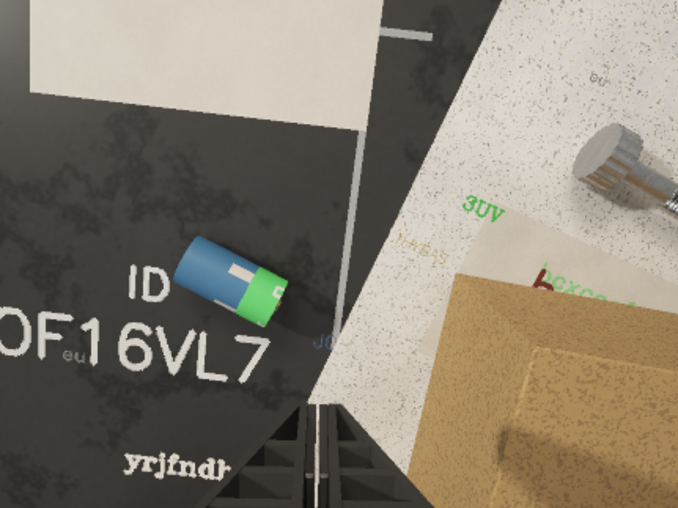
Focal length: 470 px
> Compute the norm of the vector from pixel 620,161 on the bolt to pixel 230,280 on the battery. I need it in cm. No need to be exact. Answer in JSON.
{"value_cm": 18}
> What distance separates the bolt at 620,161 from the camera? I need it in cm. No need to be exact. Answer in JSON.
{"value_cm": 21}
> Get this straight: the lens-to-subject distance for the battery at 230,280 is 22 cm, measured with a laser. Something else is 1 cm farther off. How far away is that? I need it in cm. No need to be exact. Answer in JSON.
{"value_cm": 23}
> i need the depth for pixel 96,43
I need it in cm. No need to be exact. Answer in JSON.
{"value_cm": 22}
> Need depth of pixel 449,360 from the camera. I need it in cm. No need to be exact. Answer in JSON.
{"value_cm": 23}
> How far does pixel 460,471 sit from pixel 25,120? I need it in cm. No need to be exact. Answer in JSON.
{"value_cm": 26}
